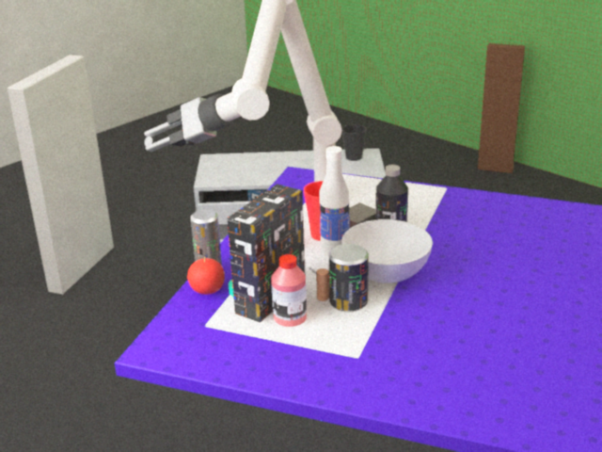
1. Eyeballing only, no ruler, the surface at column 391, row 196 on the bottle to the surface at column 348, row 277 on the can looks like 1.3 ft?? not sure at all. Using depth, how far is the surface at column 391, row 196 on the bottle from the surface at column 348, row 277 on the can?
1 ft
